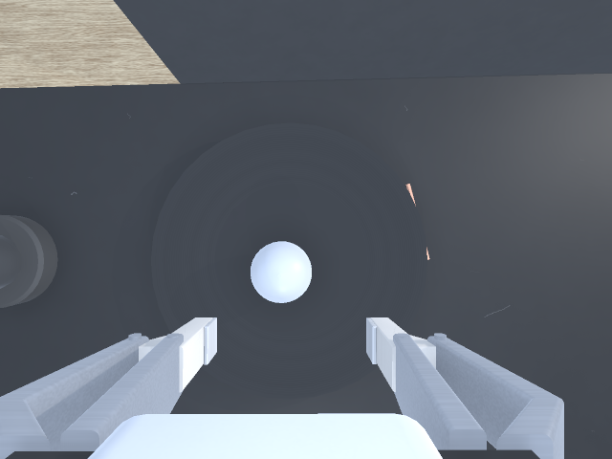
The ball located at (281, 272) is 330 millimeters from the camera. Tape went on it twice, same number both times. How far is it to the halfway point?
165 millimeters.
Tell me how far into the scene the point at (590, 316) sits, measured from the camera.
416 millimeters.
